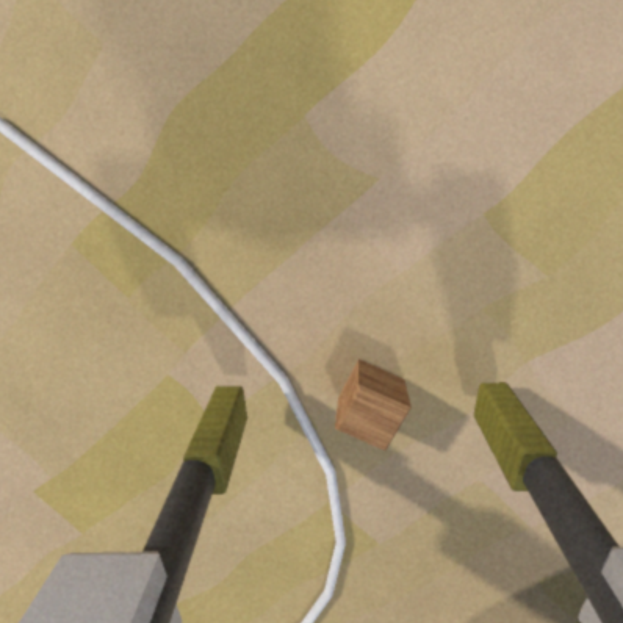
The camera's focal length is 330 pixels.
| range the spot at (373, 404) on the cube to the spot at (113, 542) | 0.163 meters. |
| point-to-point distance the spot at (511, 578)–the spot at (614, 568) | 0.118 meters. |
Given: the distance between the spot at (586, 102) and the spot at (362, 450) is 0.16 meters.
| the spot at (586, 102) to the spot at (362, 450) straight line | 0.16 meters. |
